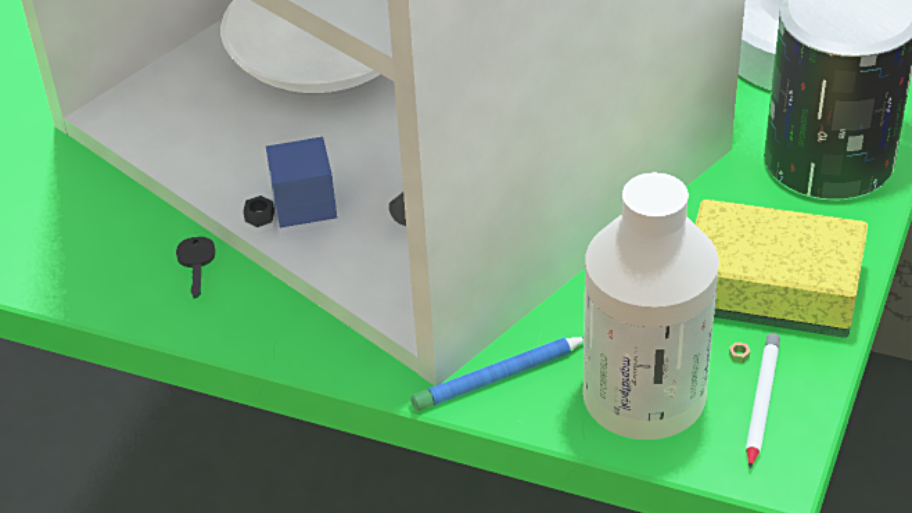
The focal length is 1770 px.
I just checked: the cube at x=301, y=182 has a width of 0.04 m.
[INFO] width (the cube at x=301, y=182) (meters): 0.04
